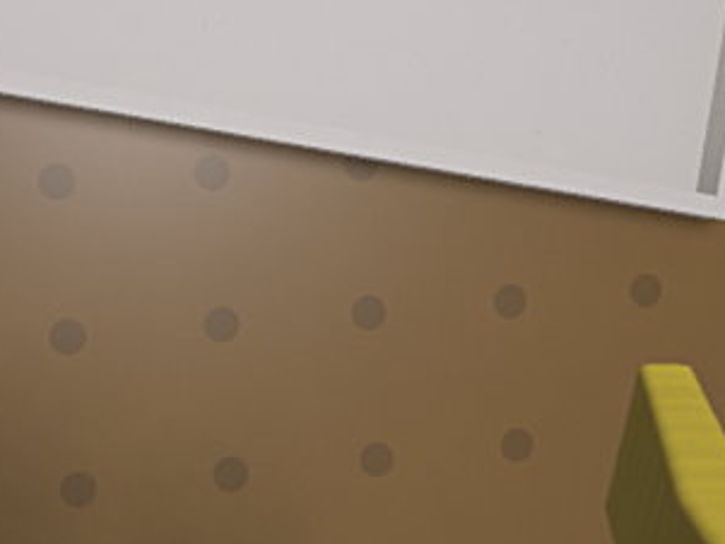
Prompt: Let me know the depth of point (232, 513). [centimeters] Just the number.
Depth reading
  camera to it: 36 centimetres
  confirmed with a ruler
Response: 36

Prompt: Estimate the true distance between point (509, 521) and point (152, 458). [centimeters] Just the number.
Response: 11.3

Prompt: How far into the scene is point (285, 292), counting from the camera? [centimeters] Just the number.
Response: 35.9

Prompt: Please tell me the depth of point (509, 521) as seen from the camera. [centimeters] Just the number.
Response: 38.2

